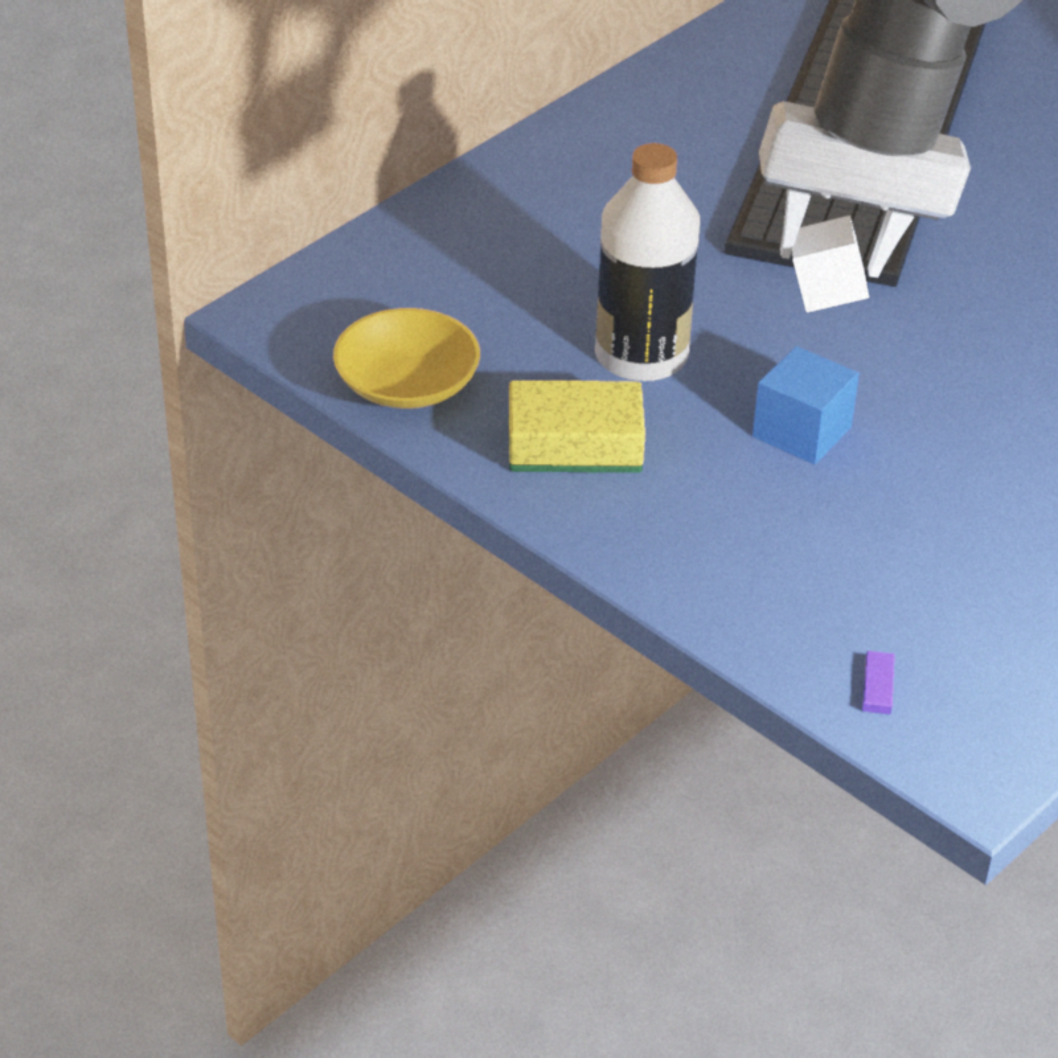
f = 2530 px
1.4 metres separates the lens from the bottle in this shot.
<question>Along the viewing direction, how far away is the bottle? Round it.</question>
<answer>1.4 metres</answer>
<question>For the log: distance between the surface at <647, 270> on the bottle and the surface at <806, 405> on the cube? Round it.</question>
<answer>About 0.1 metres</answer>
